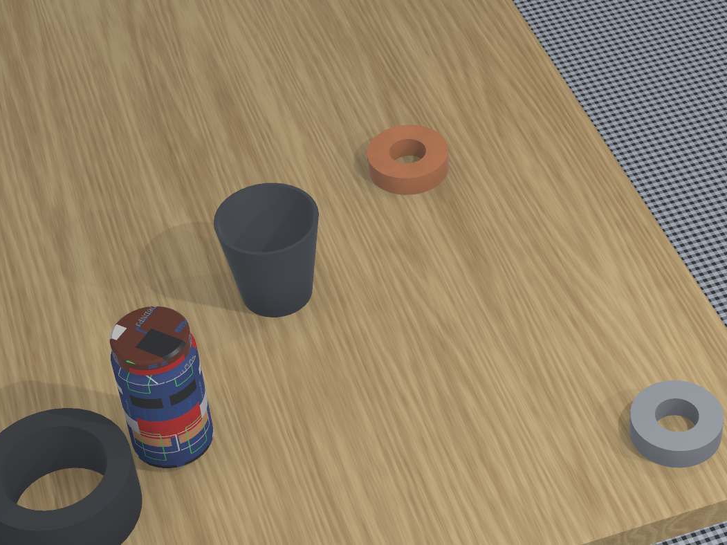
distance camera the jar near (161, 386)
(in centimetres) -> 120 cm
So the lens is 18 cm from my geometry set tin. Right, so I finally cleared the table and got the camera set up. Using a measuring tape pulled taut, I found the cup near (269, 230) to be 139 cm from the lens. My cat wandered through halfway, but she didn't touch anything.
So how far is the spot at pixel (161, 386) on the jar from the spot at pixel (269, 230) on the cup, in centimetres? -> 23 cm
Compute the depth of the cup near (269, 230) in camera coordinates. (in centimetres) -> 139 cm
